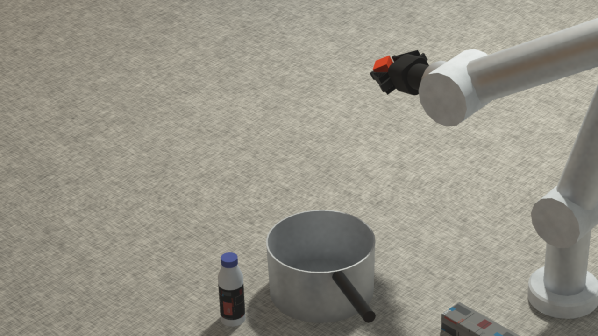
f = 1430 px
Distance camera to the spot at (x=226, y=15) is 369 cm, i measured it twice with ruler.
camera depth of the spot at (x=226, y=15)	369 cm
